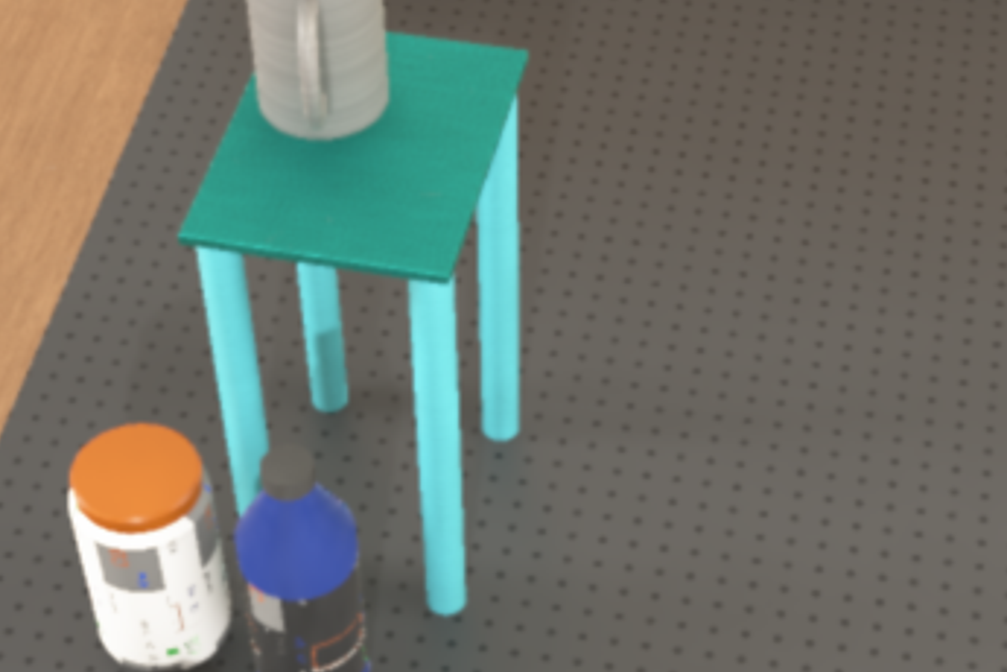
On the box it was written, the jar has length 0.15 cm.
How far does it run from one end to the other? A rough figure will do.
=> I think there's been a mix-up: it looks like 0.15 metres, not 0.15 cm.
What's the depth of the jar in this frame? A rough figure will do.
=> 1.29 metres.
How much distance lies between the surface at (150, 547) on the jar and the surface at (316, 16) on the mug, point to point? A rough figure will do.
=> 0.31 metres.
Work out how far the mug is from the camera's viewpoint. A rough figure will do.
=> 1.15 metres.
